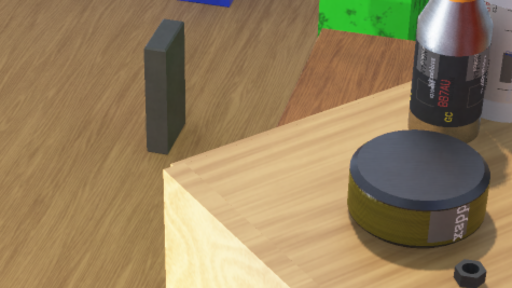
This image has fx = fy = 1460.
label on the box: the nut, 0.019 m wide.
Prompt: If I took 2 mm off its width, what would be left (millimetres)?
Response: 17 mm

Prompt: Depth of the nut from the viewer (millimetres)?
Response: 862 mm

